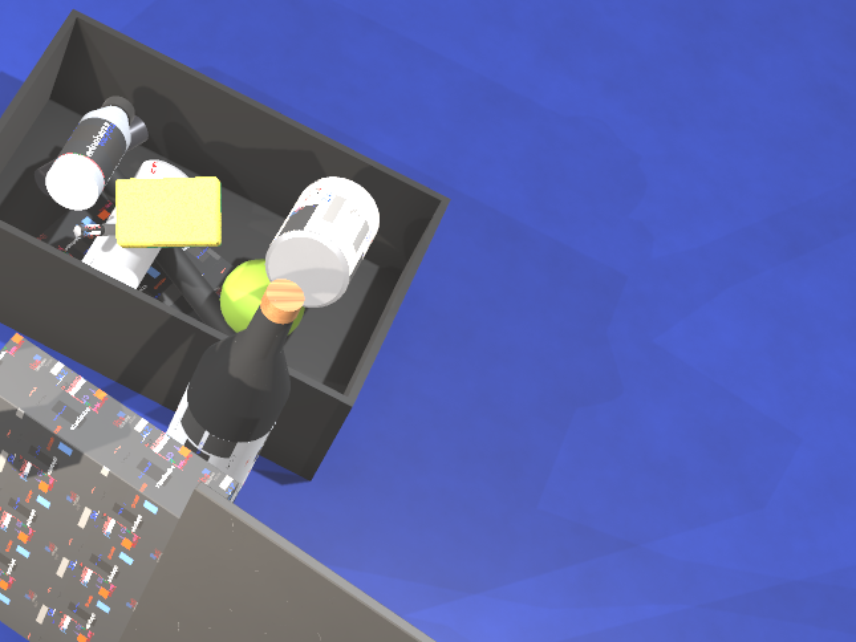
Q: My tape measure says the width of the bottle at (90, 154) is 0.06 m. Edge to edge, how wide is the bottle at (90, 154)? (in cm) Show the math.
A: Real size = 6.0 cm (from the question)
Answer: 6.0 cm
